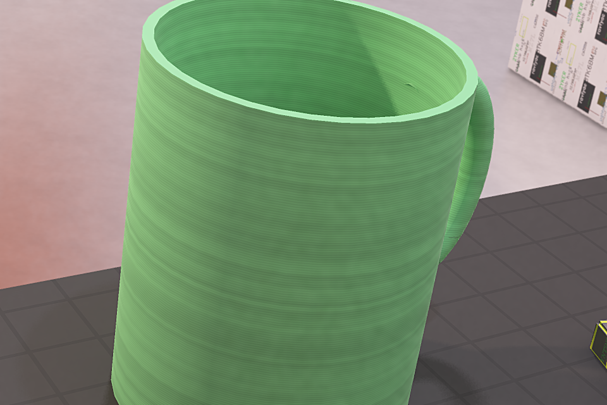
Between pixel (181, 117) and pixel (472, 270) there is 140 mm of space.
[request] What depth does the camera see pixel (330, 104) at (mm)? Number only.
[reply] 311
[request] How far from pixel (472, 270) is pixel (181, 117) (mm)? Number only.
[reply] 140
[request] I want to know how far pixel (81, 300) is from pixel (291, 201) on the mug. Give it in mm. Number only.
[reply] 98
